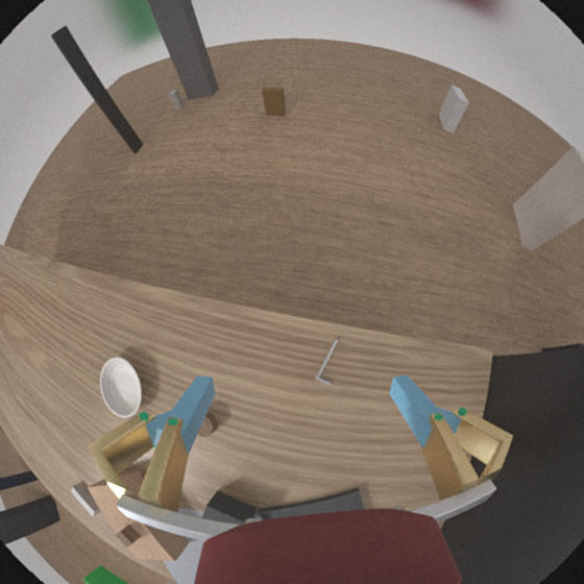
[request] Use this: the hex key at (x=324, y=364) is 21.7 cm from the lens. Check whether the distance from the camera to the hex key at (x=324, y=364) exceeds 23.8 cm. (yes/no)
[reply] No.
